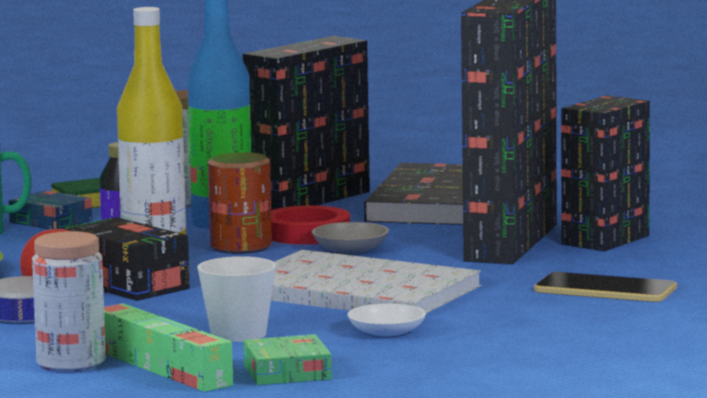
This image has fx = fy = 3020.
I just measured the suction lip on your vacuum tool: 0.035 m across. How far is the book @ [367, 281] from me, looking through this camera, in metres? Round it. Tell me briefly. The camera sees the book @ [367, 281] at a depth of 3.4 m.
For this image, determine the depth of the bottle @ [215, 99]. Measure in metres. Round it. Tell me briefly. The depth of the bottle @ [215, 99] is 3.7 m.
